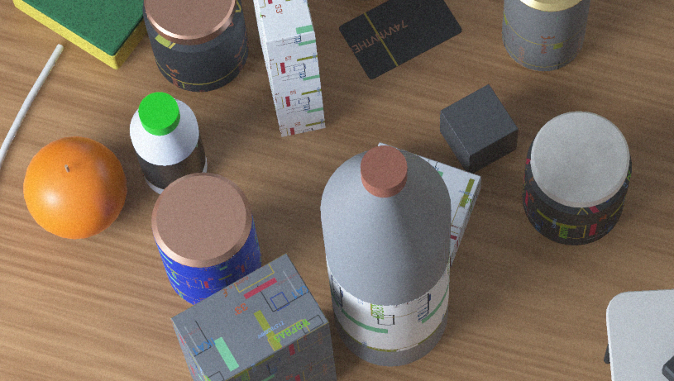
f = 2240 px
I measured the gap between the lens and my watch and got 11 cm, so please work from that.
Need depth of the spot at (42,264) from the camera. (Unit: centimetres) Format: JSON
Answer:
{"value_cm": 175}
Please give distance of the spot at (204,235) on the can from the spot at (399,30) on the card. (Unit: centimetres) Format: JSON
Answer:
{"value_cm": 28}
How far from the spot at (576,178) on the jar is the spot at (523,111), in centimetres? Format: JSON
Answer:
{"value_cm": 14}
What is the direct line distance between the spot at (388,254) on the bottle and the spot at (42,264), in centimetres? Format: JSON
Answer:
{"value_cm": 38}
